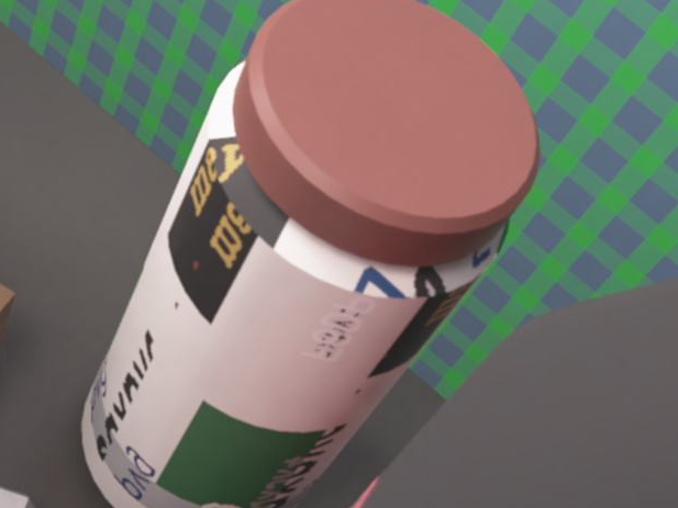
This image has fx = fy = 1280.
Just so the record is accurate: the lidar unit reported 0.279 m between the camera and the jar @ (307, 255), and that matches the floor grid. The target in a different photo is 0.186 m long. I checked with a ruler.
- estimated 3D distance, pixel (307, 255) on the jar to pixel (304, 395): 0.052 m
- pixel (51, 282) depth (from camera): 0.438 m
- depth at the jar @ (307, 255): 0.279 m
